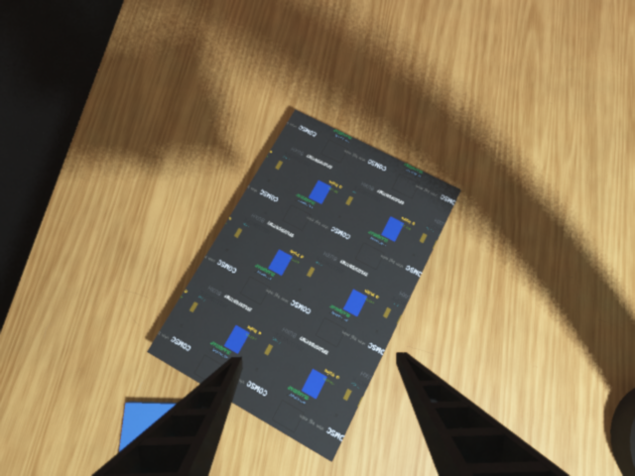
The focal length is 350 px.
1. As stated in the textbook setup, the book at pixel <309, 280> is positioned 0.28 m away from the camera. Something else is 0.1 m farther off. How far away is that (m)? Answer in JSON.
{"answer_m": 0.38}
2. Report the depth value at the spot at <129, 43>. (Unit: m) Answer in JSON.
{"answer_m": 0.344}
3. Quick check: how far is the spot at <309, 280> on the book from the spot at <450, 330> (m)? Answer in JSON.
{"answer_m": 0.123}
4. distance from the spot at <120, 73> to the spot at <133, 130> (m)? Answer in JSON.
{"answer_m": 0.063}
